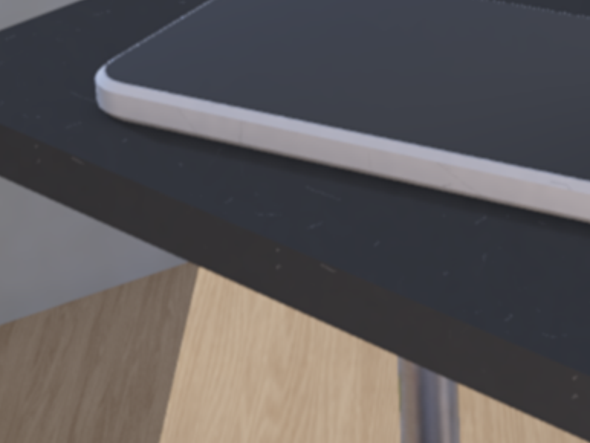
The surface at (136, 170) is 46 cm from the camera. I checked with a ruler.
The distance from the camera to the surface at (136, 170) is 46 cm.
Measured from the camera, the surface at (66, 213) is 327.4 cm away.
